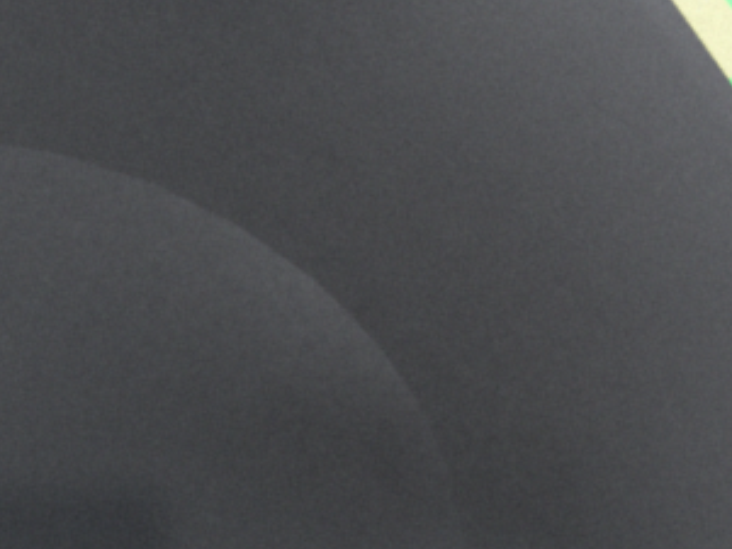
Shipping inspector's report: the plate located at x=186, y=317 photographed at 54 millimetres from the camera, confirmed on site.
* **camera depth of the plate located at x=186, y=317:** 54 millimetres
